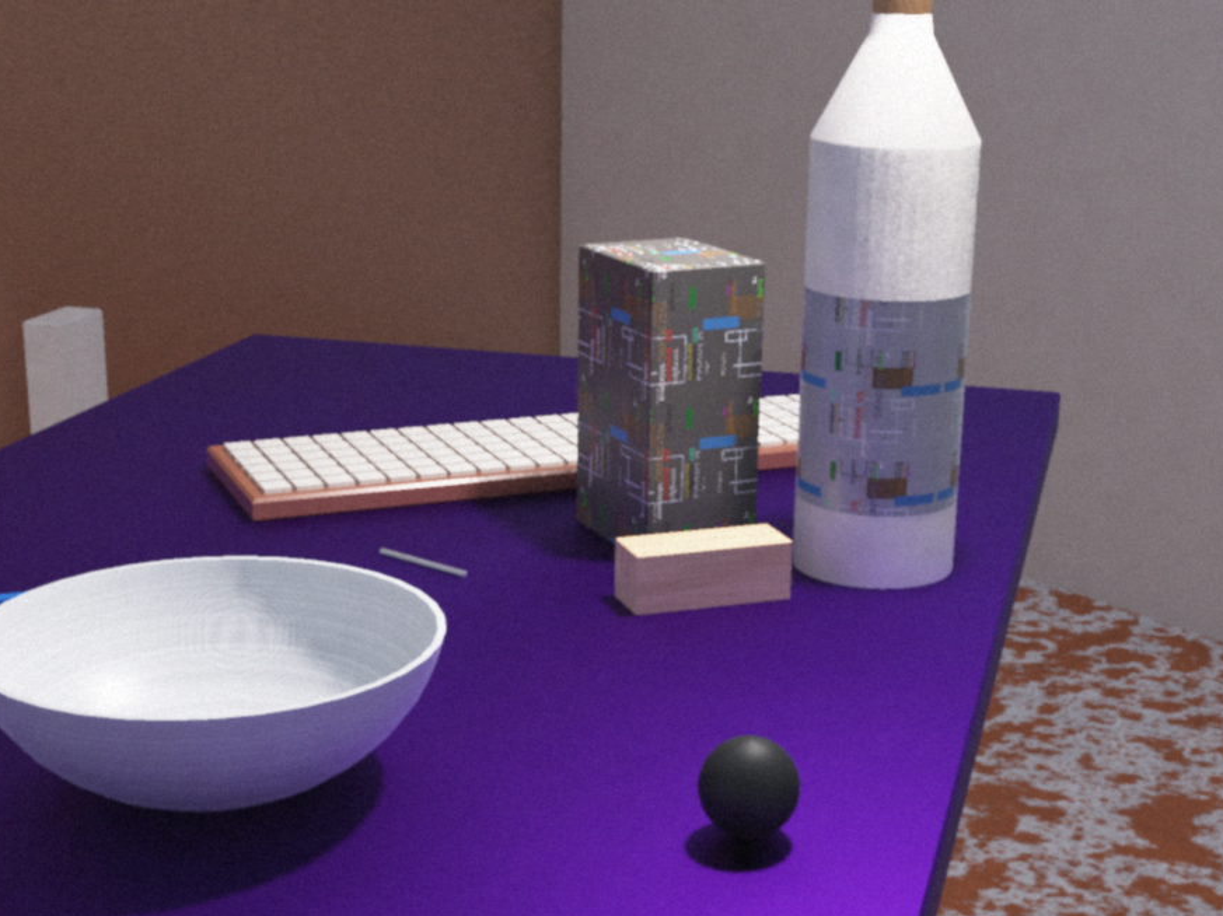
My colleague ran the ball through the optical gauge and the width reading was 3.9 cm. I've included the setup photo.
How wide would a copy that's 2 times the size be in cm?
7.8 cm
